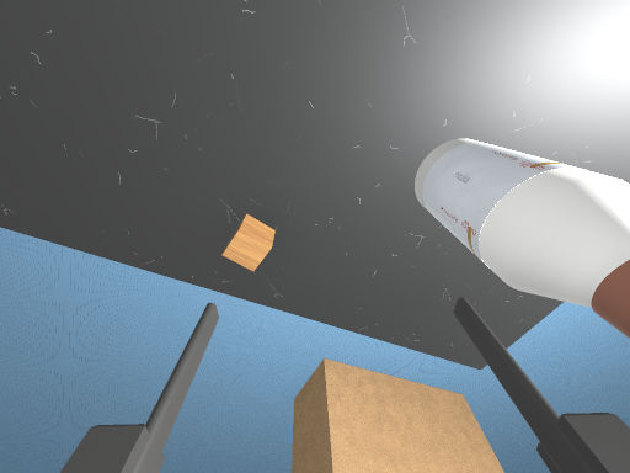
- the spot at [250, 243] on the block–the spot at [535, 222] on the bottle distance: 15.1 cm
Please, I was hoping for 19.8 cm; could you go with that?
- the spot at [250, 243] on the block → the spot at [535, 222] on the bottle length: 15.1 cm
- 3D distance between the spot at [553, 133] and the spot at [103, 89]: 28.9 cm
